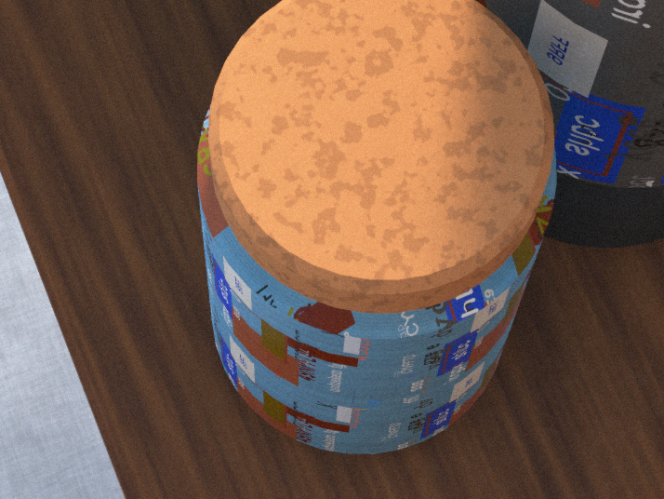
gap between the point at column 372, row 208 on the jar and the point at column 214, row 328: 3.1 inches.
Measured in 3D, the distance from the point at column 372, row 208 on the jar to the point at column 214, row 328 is 3.1 inches.
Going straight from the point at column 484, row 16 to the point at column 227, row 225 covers 1.9 inches.
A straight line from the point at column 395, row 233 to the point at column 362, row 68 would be 1 inch long.
